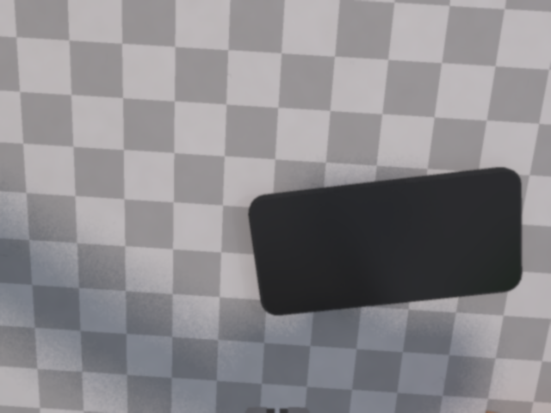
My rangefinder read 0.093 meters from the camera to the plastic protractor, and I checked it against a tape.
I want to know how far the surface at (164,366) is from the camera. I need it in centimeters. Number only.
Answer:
30.9
